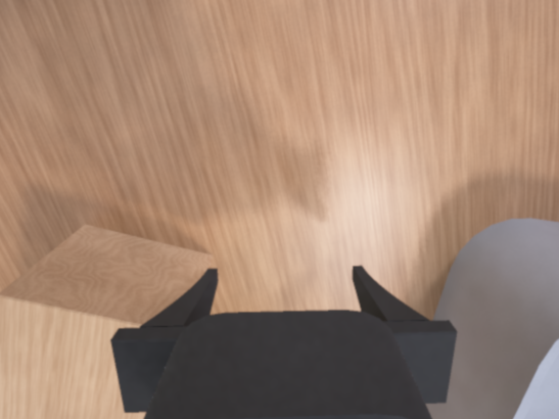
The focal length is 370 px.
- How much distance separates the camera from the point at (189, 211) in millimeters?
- 178 mm
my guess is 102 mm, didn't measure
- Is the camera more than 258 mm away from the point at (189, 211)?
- no
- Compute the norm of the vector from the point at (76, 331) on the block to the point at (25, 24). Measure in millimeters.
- 120 mm
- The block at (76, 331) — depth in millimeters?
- 128 mm
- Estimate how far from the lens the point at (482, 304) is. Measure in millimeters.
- 161 mm
